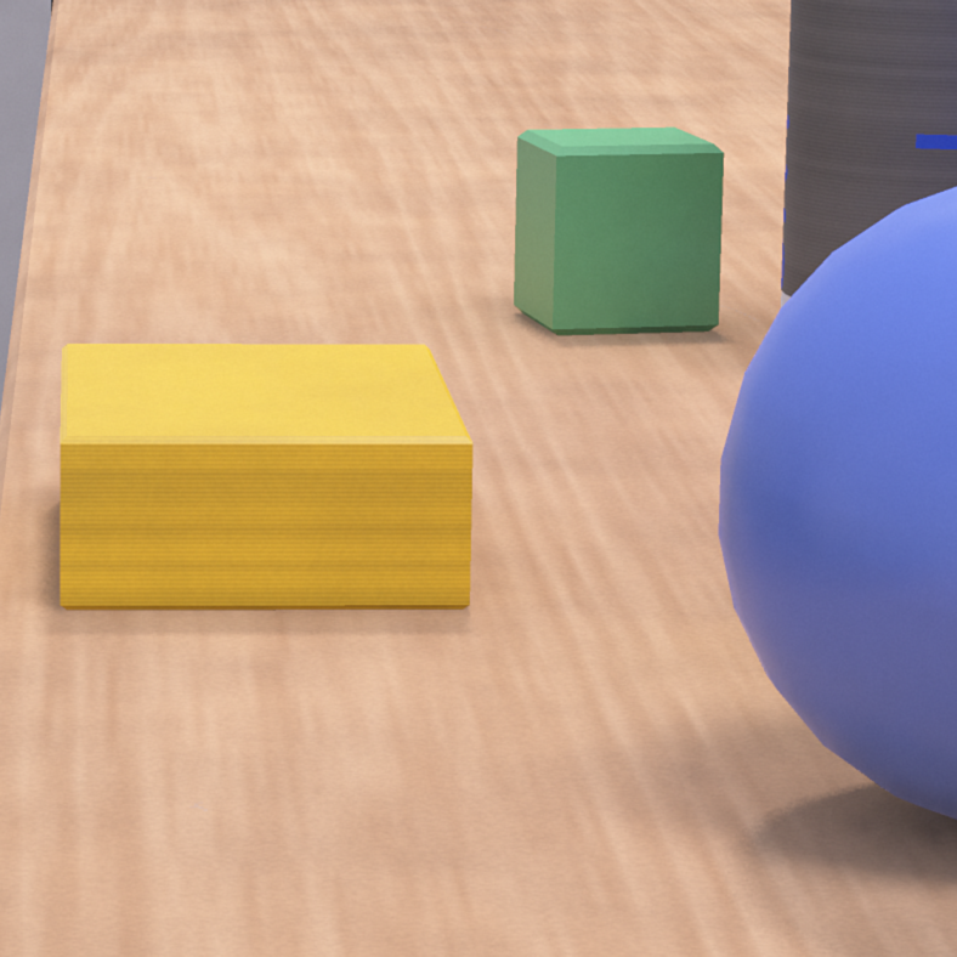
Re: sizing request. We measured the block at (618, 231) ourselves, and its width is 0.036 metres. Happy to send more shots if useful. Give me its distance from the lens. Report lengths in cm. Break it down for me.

True span = 3.6 cm (from the question)
Opposite edges: (515, 231), (720, 231)
Span in the image = 720 - 515 = 205 px
Focal length ≈ 4290 px
Distance = focal length * true span / span in the image = 4290 * 3.6 / 205 = 75.3 cm
